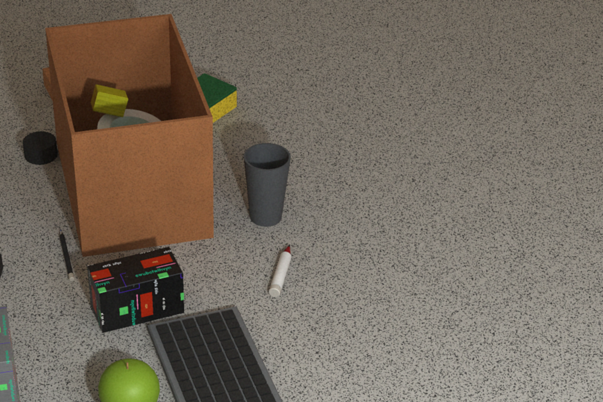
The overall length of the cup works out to 0.13 m.
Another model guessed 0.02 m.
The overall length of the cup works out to 0.13 m.
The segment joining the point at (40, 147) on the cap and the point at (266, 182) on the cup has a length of 0.41 m.
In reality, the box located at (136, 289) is 0.13 m wide.
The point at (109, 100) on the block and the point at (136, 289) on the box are 0.36 m apart.
